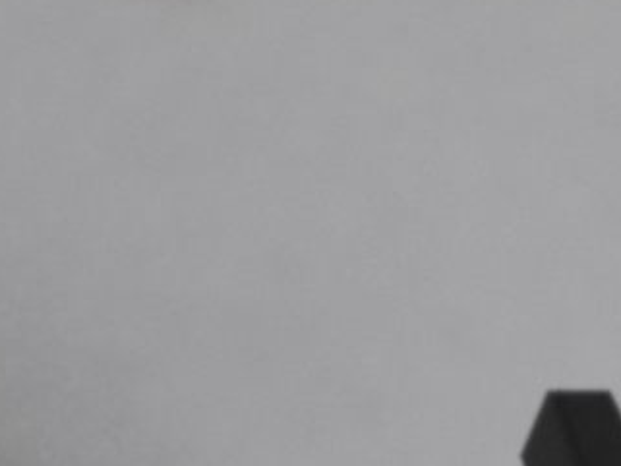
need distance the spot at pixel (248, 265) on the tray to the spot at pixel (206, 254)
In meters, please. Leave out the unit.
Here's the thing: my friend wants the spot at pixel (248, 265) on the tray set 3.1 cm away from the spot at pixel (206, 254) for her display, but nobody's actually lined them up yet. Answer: 0.009
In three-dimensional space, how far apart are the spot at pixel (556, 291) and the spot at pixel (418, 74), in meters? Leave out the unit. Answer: 0.05
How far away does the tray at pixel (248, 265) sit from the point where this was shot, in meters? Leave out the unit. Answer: 0.146
